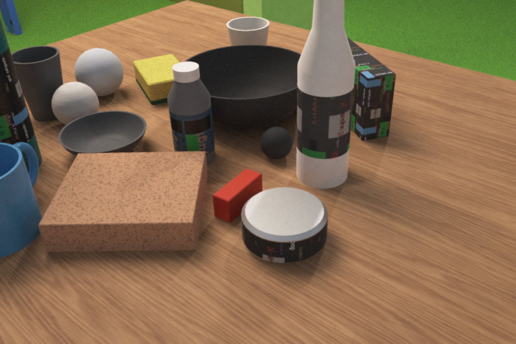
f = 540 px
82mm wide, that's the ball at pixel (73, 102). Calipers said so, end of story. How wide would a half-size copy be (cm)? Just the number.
4.1
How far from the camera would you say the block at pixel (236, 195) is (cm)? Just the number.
77.2
